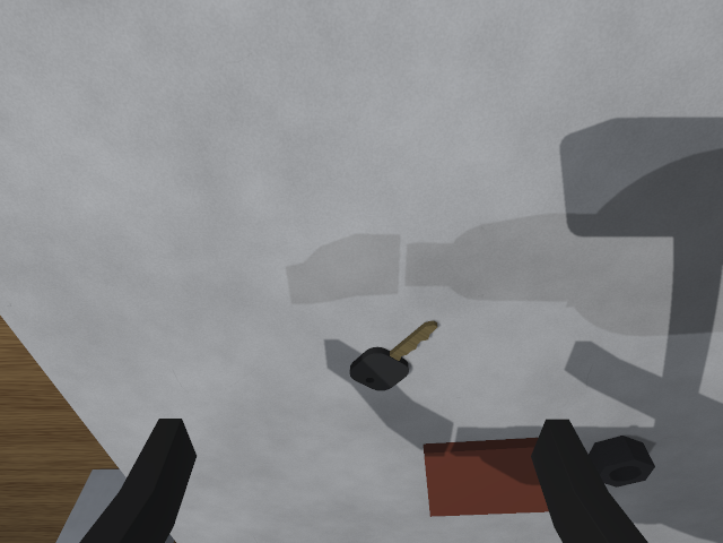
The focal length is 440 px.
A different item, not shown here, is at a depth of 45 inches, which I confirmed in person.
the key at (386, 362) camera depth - 7.7 inches
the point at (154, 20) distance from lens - 4.6 inches
